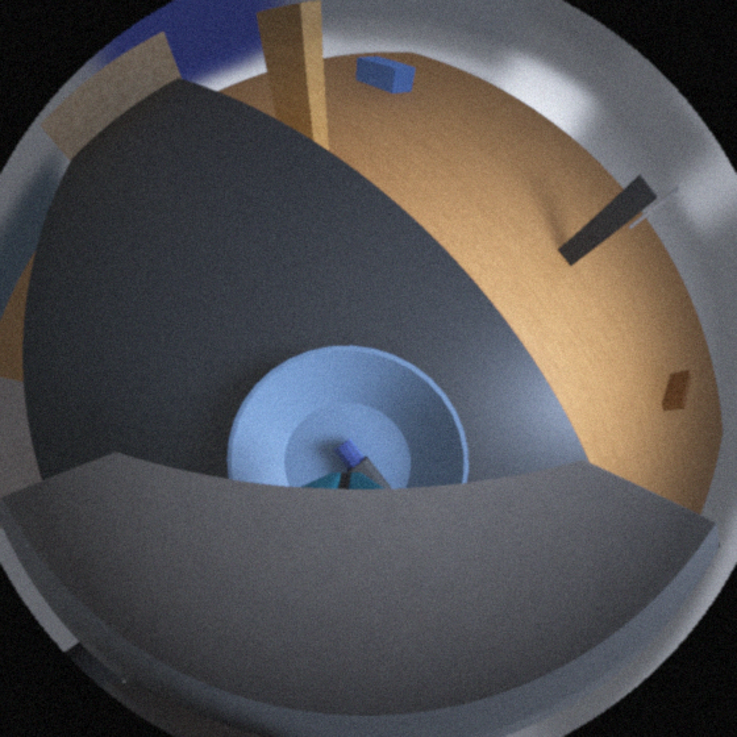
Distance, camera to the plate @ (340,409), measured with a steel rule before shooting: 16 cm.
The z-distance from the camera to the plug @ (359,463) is 14 cm.
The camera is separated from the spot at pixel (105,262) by 18 cm.
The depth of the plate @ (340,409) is 16 cm.
